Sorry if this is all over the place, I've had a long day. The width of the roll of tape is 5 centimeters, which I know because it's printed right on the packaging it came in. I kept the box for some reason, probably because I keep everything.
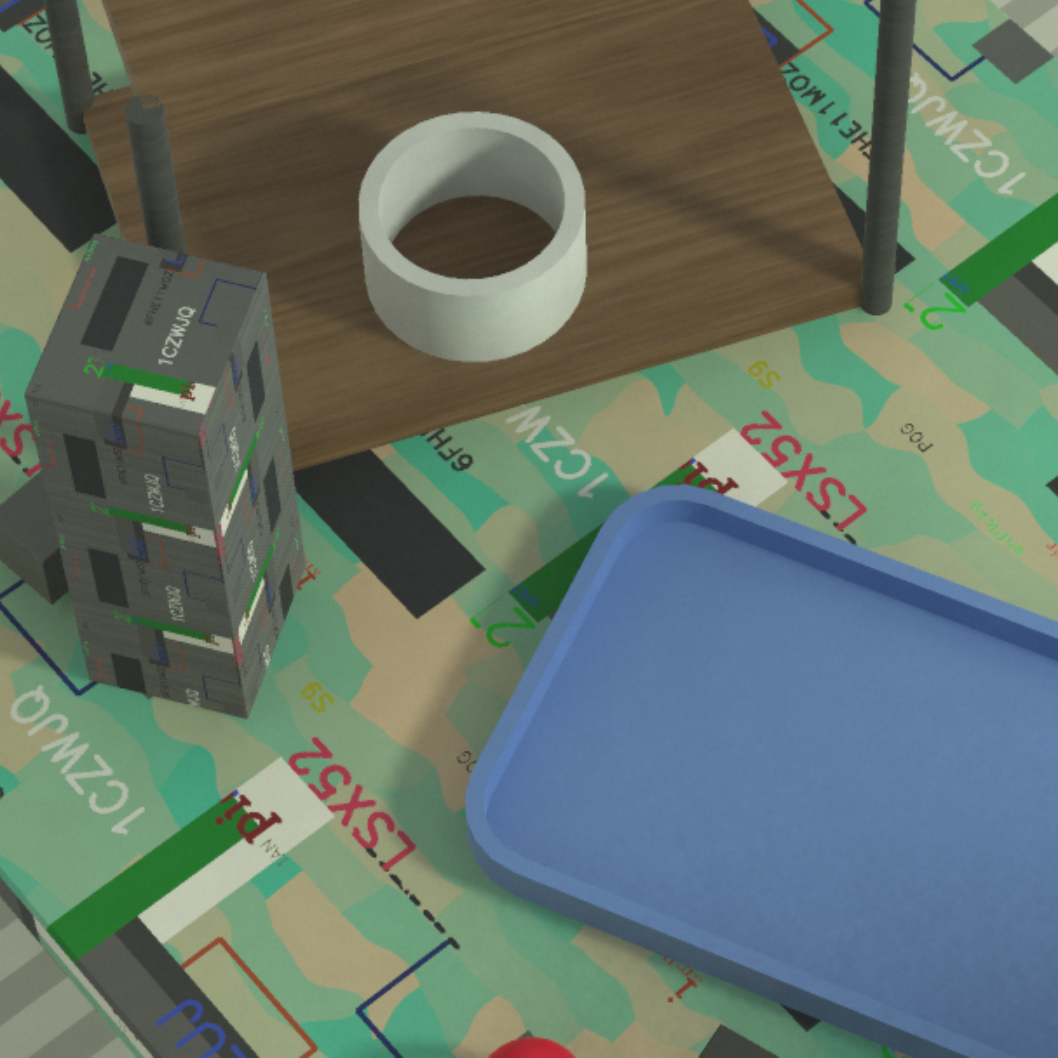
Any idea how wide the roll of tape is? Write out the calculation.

Actual size ≈ 5.0 cm (as stated)
So the width is 5.0 cm.
